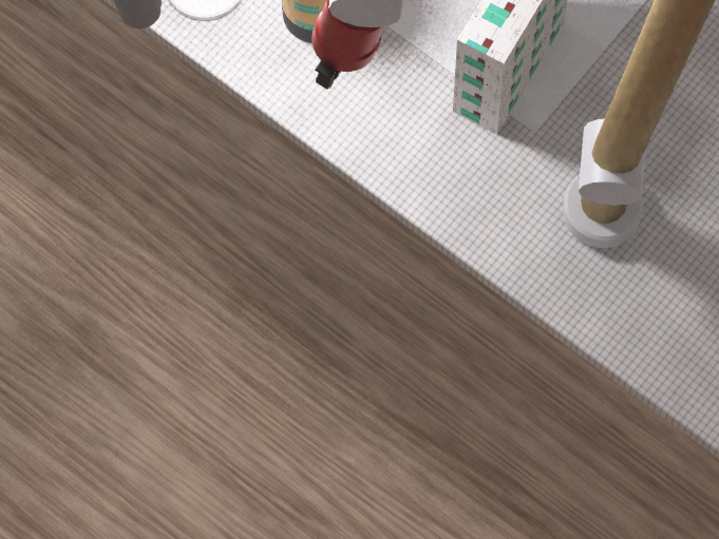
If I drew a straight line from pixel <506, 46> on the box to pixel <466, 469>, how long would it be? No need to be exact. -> 0.9 metres
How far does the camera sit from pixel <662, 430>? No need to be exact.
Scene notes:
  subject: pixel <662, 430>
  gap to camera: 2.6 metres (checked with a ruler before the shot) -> 2.6 metres
